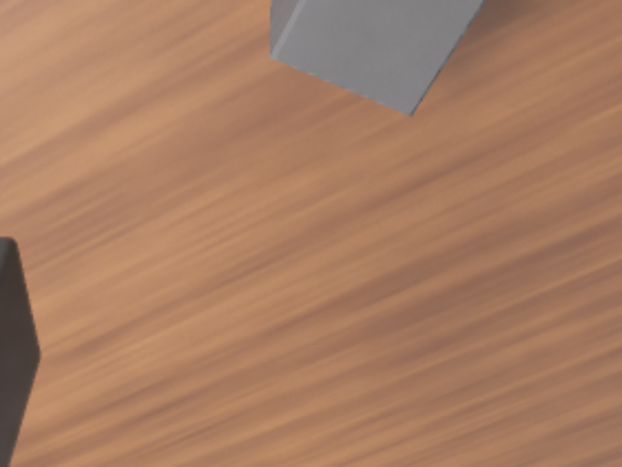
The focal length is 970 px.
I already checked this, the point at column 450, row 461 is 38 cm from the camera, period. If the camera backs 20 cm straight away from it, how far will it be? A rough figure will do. 58 cm
